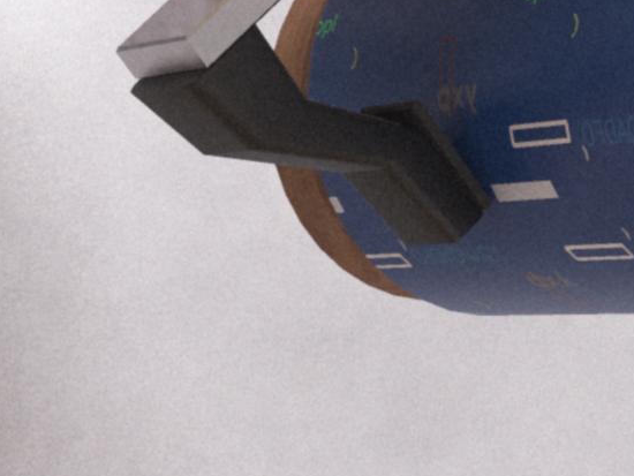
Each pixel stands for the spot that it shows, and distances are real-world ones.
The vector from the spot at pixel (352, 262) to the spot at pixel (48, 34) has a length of 9 inches.
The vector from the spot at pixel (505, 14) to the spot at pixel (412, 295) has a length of 3.3 inches.
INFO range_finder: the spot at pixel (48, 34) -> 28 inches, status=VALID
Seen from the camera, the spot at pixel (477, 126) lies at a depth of 17.6 inches.
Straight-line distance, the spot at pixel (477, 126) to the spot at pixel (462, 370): 8.8 inches.
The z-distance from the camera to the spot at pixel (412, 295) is 20.1 inches.
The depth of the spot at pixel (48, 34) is 28 inches.
